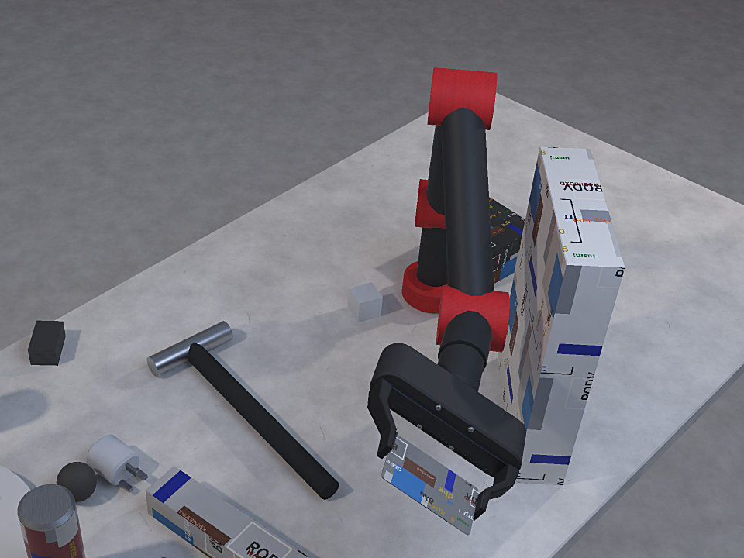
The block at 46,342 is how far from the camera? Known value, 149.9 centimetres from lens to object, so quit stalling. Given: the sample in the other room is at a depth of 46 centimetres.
Using the given value, 149.9 centimetres.
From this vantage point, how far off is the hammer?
Depth: 141.5 centimetres.
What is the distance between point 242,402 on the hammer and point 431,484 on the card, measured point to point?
It comes to 46.7 centimetres.
